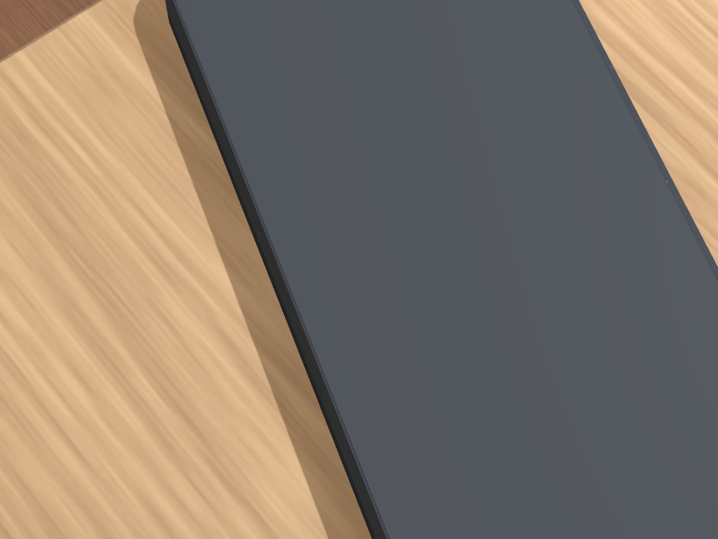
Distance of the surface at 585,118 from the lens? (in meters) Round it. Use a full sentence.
The z-distance from the camera to the surface at 585,118 is 0.35 m.
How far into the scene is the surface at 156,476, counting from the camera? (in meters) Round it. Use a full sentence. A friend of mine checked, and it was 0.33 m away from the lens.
The surface at 156,476 has a depth from the camera of 0.33 m.
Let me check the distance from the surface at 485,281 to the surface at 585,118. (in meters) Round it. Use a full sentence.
The direct distance between the surface at 485,281 and the surface at 585,118 works out to 0.04 m.
